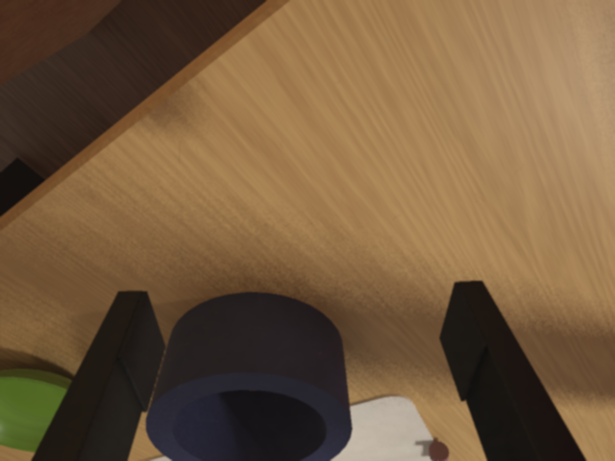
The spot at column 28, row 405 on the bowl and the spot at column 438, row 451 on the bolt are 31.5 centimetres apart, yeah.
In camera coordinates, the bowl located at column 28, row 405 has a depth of 30.5 centimetres.
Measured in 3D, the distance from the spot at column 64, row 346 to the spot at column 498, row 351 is 27.1 centimetres.
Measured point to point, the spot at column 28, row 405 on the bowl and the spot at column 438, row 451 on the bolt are 31.5 centimetres apart.
